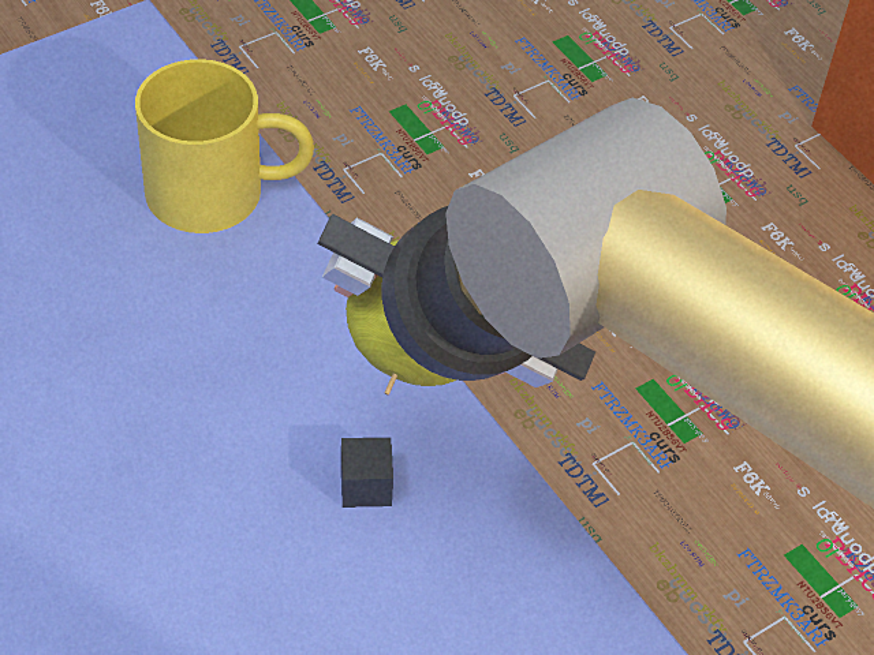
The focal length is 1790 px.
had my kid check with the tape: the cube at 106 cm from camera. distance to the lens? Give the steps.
Distance = 106.0 cm, as given
No estimate is needed, so the answer is 106.0 cm.
